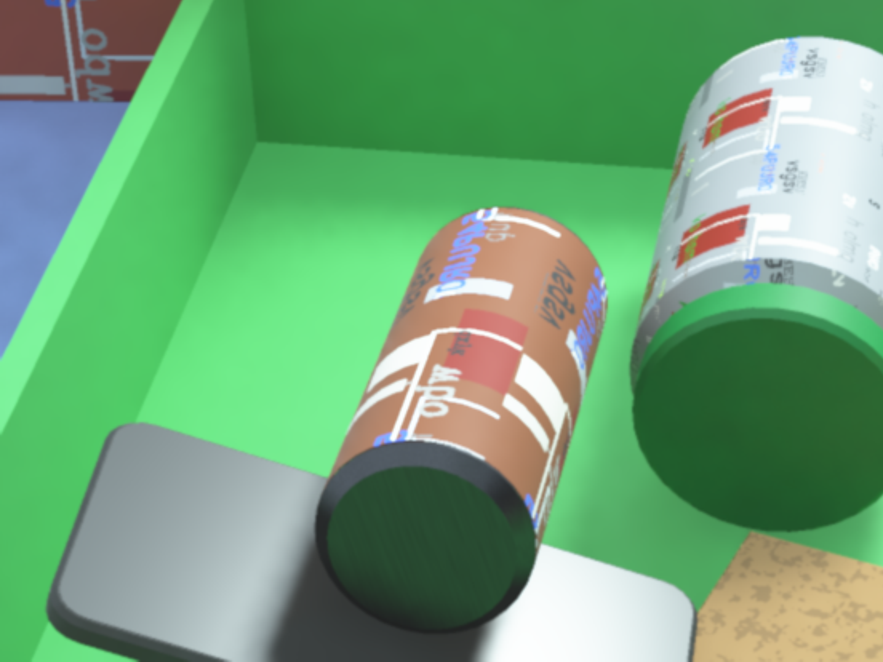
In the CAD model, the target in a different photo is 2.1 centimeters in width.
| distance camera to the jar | 83.3 centimeters |
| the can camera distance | 74.9 centimeters |
